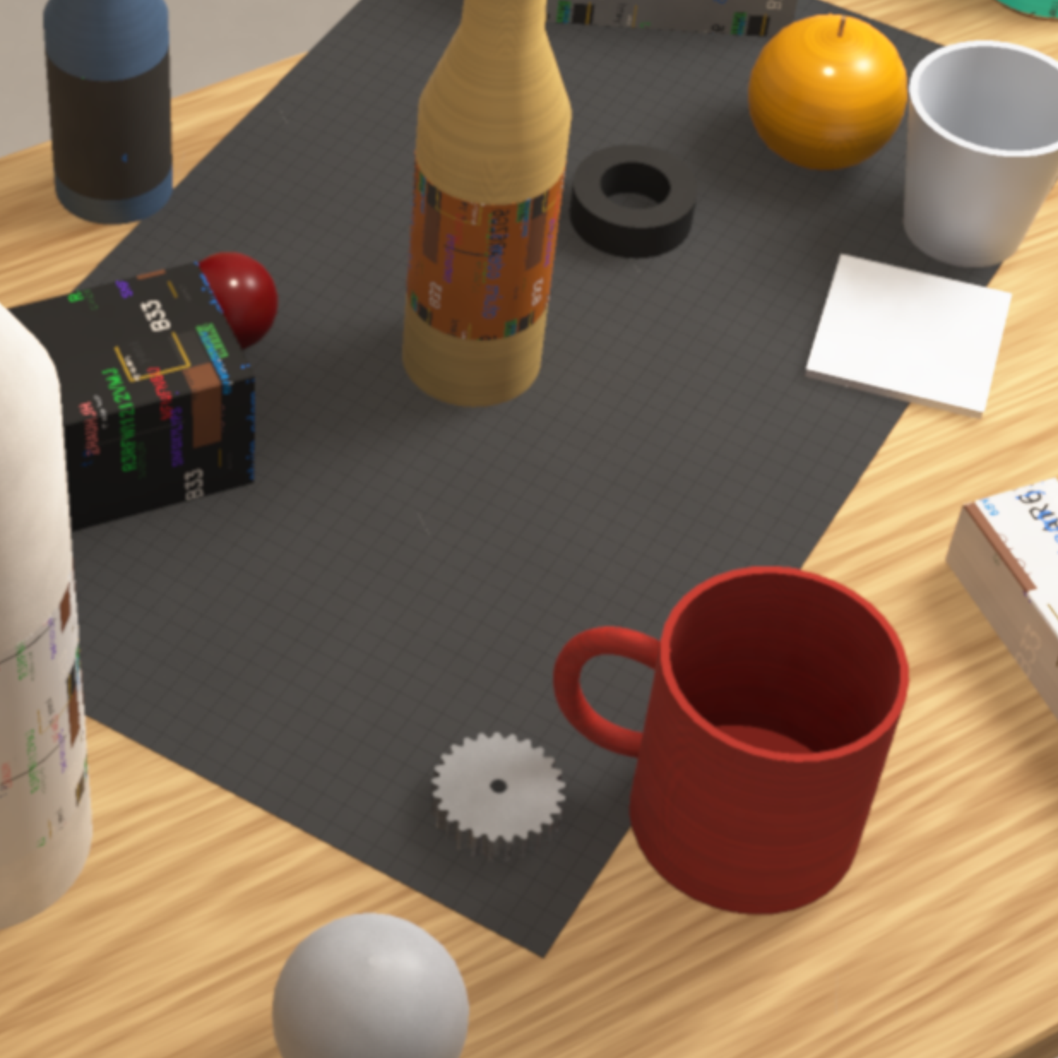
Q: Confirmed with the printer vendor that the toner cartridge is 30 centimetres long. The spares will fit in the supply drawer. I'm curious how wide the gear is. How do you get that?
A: Distance from the camera ~ 96.3 cm
Edge pixels: (432, 796), (564, 796)
Apparent span = 564 - 432 = 132 px
Focal length ~ 2600 px
Real span = distance from the camera * apparent span / focal length = 96.3 * 132 / 2600 = 4.9 cm
